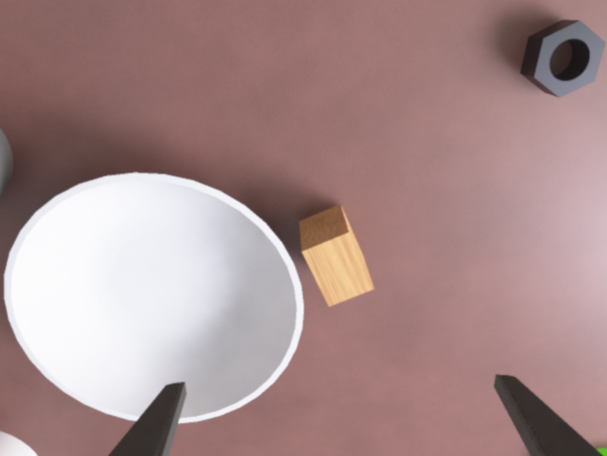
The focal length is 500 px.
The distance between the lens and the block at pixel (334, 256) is 212 millimeters.
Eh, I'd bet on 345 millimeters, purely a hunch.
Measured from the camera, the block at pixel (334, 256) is 212 millimeters away.
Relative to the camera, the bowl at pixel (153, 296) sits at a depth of 249 millimeters.
